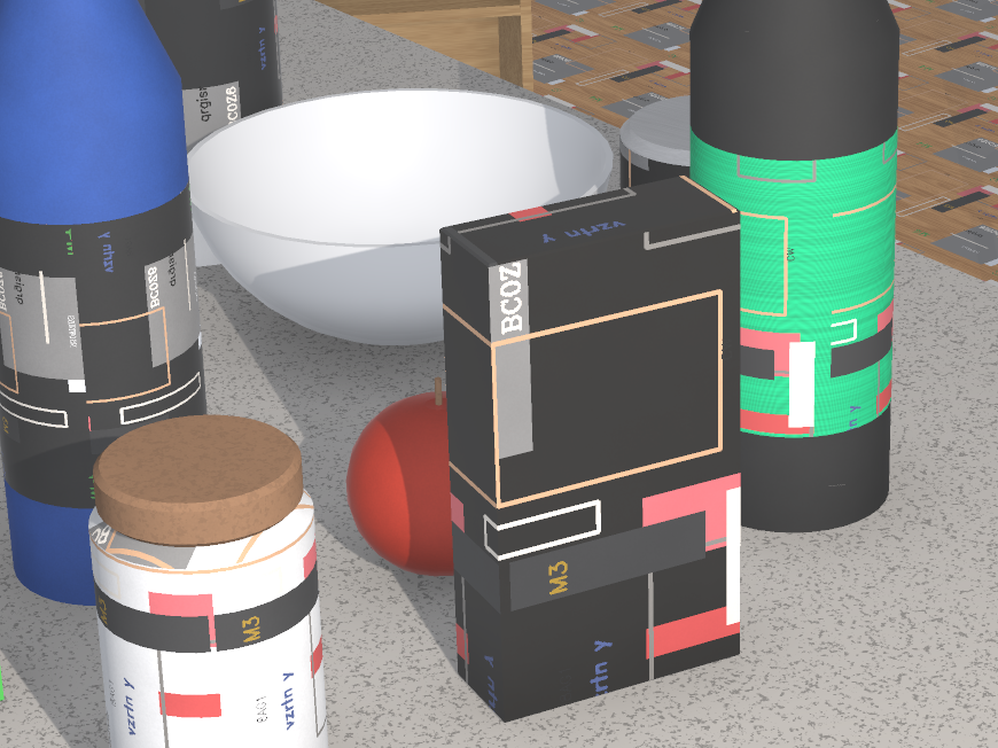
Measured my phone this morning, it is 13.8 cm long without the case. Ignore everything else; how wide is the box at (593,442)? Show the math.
Depth ~ 102.3 cm
Opposite edges: (448, 455), (738, 443)
Size in the image = sqrt((738 - 448)**2 + (455 - 443)**2) = 290 px
Focal length ~ 3050 px
Actual size = depth * size in the image / focal length = 102.3 * 290 / 3050 = 9.7 cm
